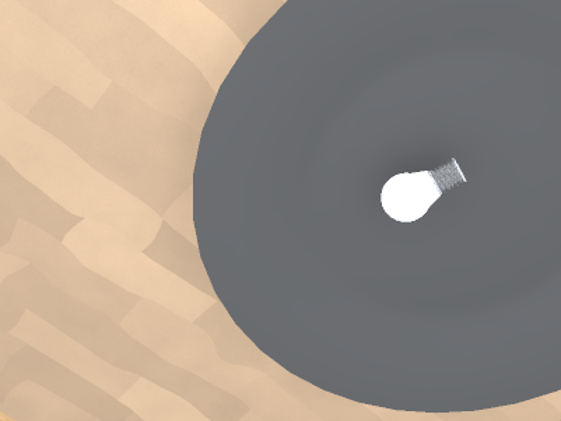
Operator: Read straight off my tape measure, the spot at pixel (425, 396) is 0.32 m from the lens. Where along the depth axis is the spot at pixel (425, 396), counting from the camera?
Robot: That's 0.32 m.
